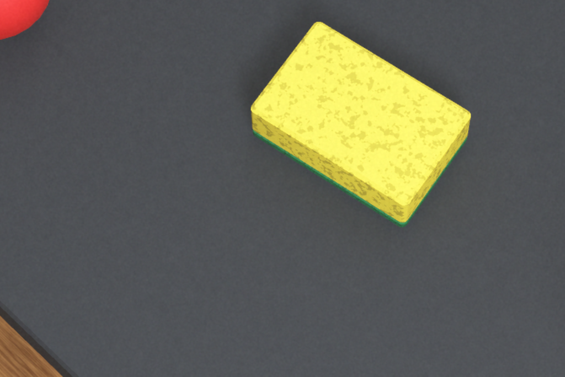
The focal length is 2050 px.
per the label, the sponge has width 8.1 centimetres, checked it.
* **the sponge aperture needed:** 8.1 centimetres
